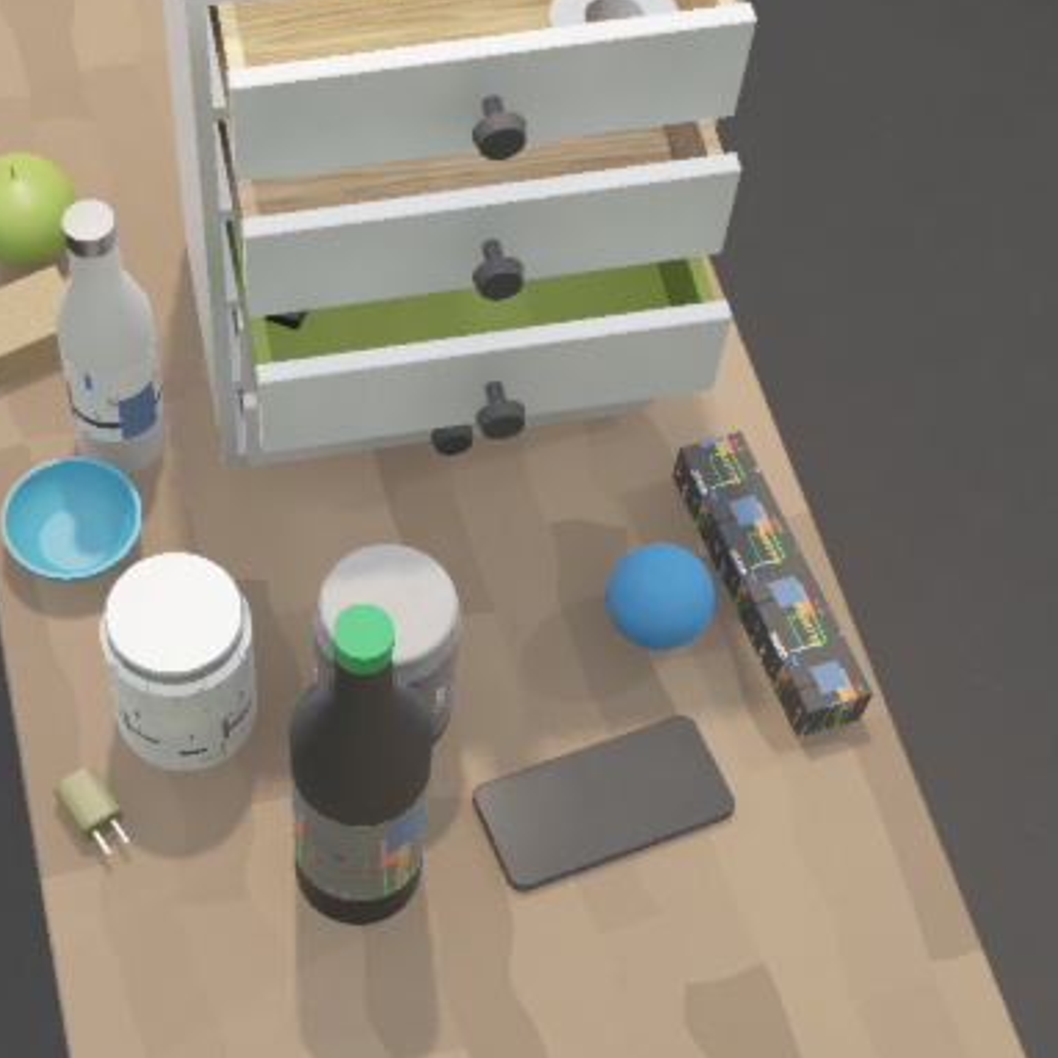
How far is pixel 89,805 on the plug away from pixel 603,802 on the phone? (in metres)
0.31 m.

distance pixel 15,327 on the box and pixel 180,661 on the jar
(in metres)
0.34 m.

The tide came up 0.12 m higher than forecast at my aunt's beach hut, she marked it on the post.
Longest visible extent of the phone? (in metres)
0.15 m.

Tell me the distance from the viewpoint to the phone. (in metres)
1.3 m.

